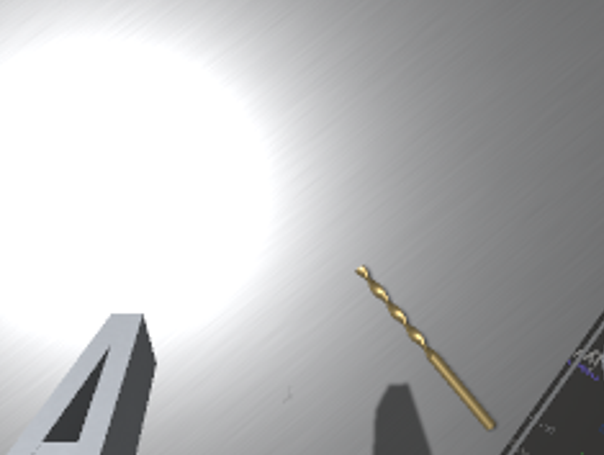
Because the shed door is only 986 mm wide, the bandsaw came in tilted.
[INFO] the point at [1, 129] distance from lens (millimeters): 269
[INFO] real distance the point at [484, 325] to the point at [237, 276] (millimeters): 75
